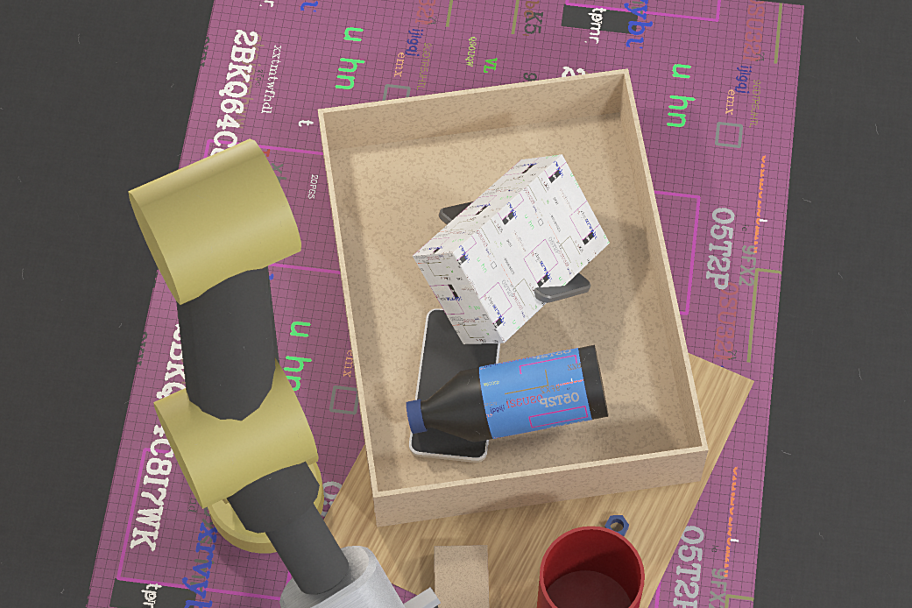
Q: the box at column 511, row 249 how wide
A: About 0.1 meters.
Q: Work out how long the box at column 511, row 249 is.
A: About 0.17 meters.
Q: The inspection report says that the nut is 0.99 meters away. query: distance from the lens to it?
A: 0.99 meters.
